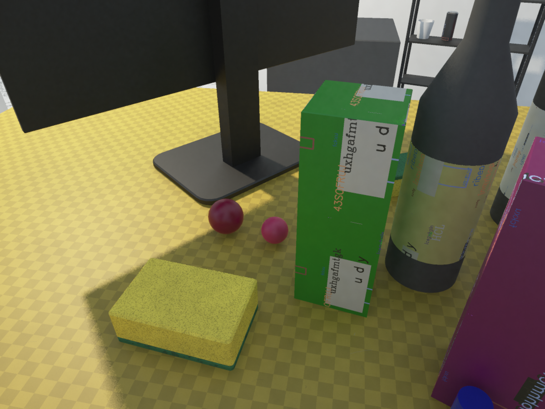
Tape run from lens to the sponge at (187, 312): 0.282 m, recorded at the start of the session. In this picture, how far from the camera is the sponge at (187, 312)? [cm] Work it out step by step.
Depth ≈ 28.2 cm (your figure)
Answer: 28.2 cm
